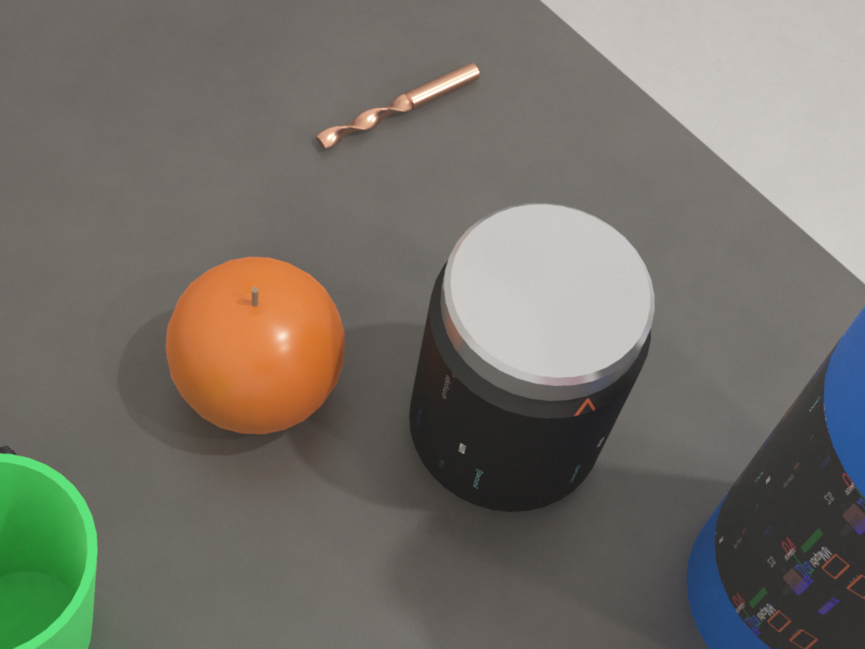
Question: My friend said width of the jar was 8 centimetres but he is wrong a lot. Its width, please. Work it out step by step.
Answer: Depth ≈ 48.0 cm
Edge pixels: (428, 308), (624, 404)
Span in pixels = √((624 - 428)² + (404 - 308)²) = 218 px
Focal length ≈ 1380 px
Real span = depth · span in pixels / focal length = 48.0 · 218 / 1380 = 7.6 cm
